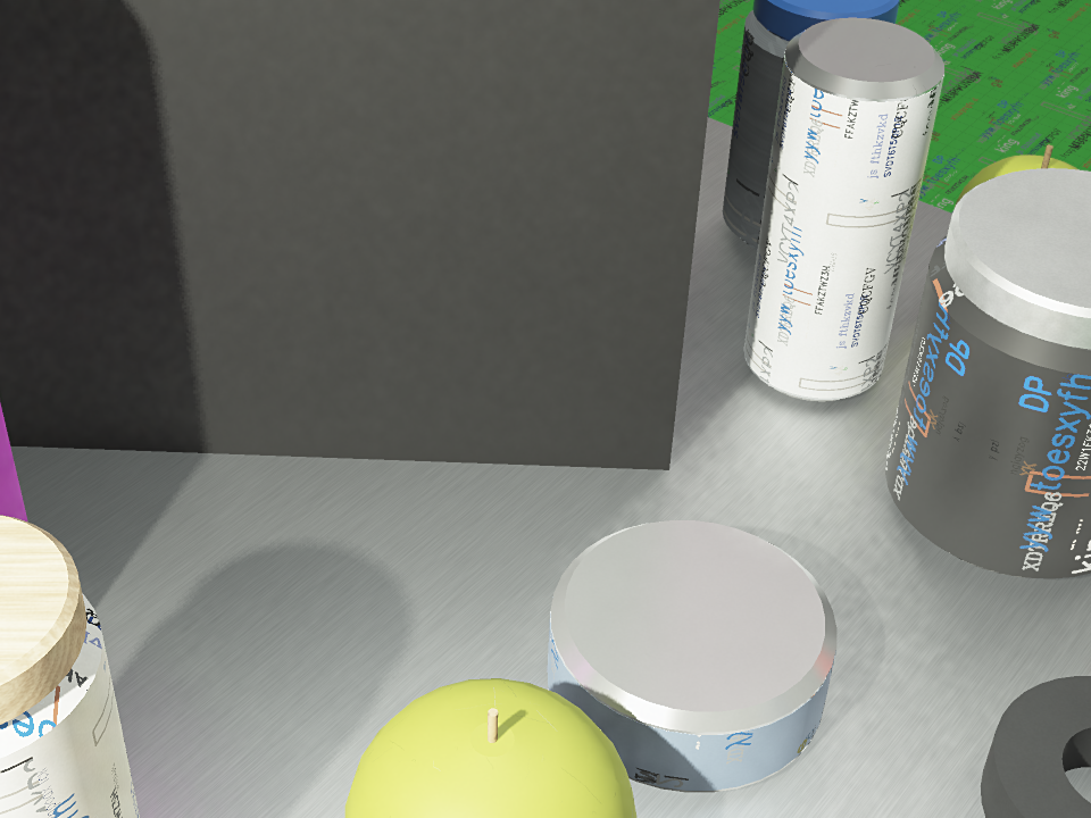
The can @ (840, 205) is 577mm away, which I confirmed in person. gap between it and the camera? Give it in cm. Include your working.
Distance from the camera ≈ 57.7 cm (from the question)
There's nothing to calculate: the depth is 57.7 cm.
